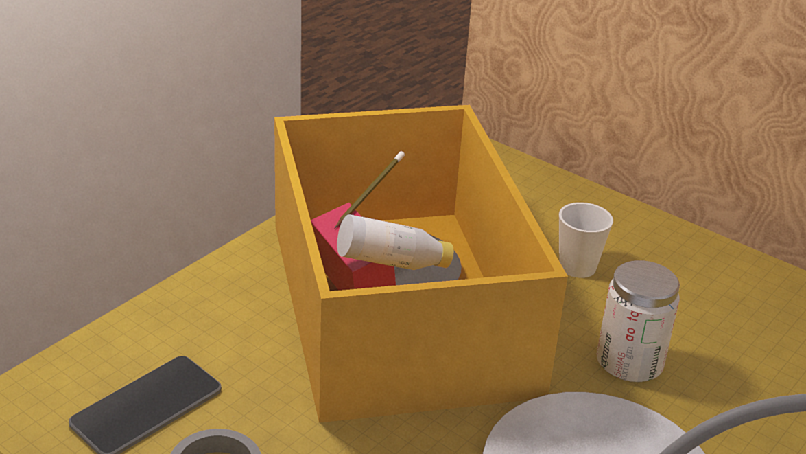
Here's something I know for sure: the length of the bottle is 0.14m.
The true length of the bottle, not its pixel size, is 0.14m.
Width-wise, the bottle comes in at 0.05m.
